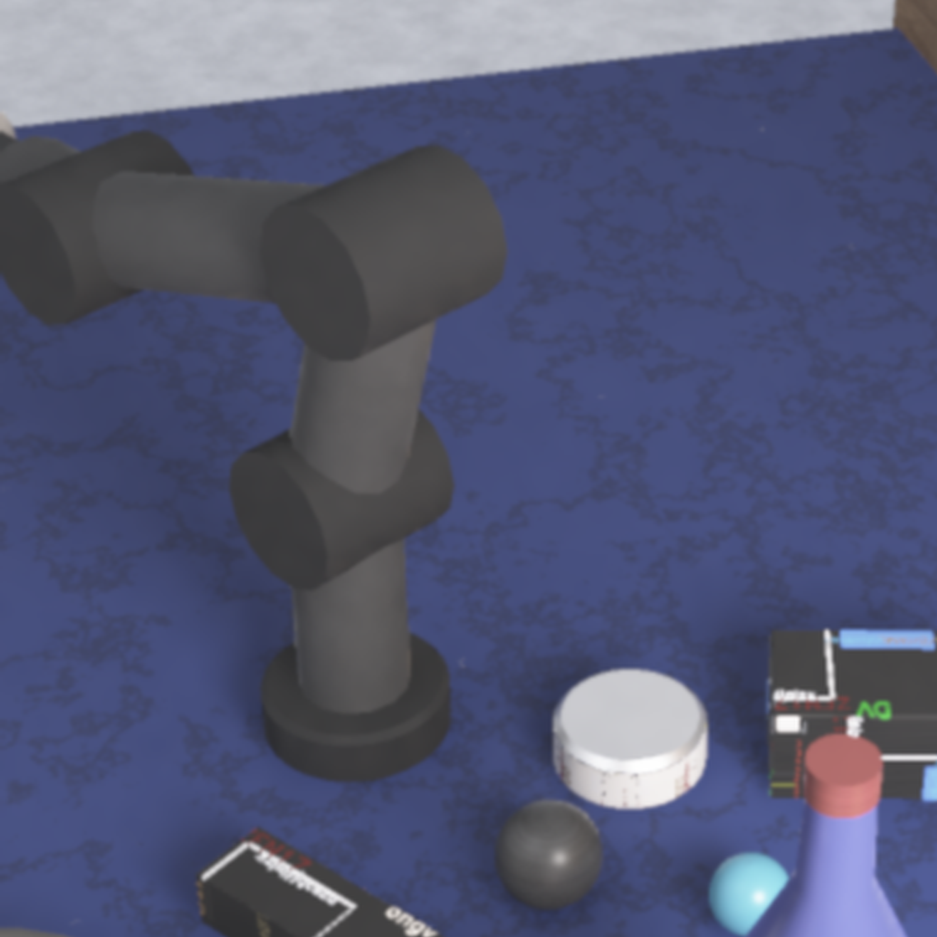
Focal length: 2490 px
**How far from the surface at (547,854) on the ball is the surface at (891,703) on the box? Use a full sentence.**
The 3D distance between the surface at (891,703) on the box and the surface at (547,854) on the ball comes to 0.21 m.

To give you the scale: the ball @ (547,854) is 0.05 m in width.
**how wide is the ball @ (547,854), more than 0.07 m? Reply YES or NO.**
NO

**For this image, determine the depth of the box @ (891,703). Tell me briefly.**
The depth of the box @ (891,703) is 1.25 m.

